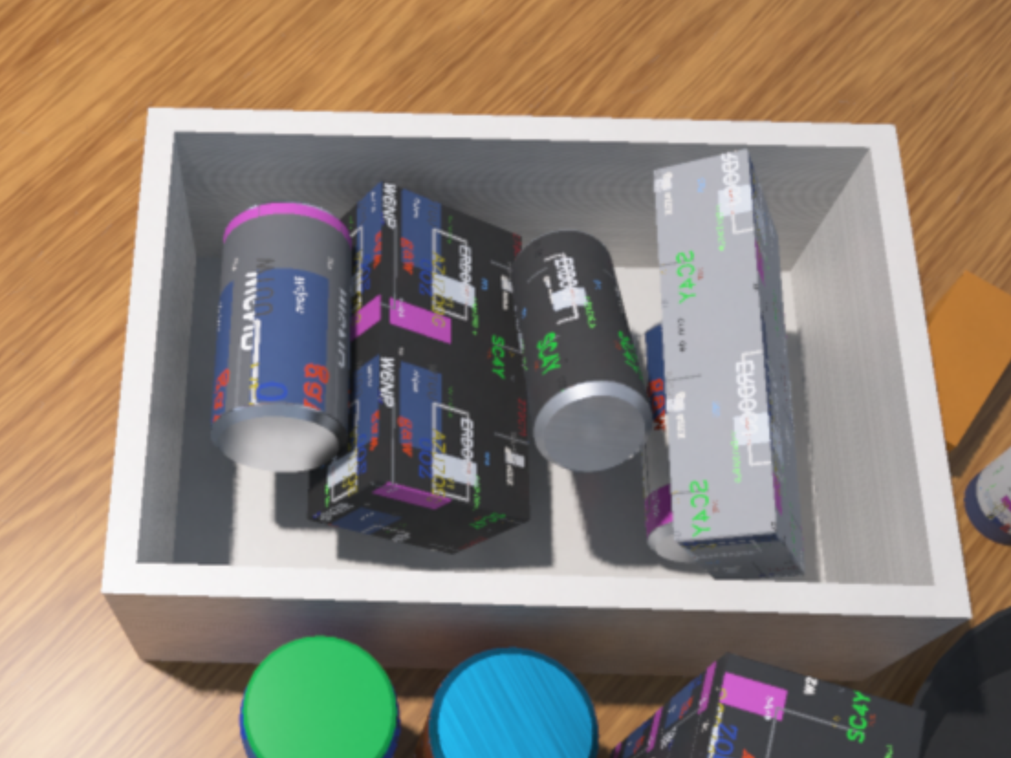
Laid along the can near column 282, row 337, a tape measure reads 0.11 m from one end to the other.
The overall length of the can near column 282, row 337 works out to 0.11 m.
